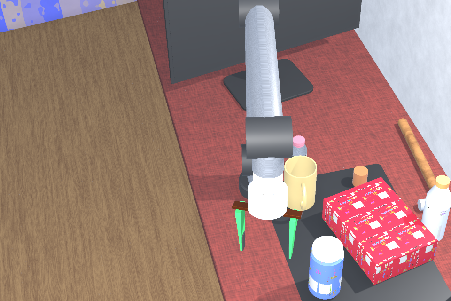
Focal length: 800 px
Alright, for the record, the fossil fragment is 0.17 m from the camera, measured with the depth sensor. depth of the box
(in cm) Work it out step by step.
Actual span: about 23.2 cm
Endpoints: (349, 189), (410, 268)
Apparent span = sqrt((410 - 349)^2 + (268 - 189)^2) = 100 px
Distance = focal length * actual span / apparent span = 800 * 23.2 / 100 = 185.6 cm
